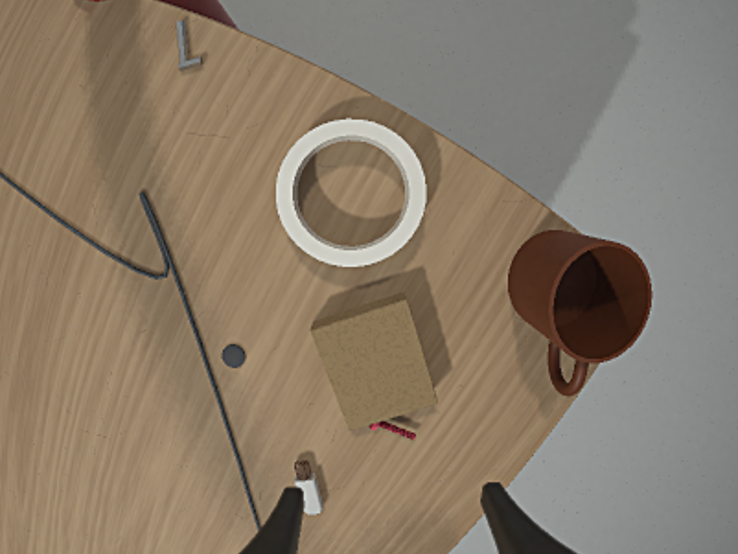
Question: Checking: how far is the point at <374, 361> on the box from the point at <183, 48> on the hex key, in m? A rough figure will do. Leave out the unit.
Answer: 0.27

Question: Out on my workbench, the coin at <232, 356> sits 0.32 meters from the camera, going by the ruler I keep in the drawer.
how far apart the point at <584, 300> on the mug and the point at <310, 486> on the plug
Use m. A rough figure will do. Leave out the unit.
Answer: 0.27

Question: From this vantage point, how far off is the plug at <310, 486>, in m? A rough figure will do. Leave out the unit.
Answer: 0.33

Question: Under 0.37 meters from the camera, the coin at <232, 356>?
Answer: yep

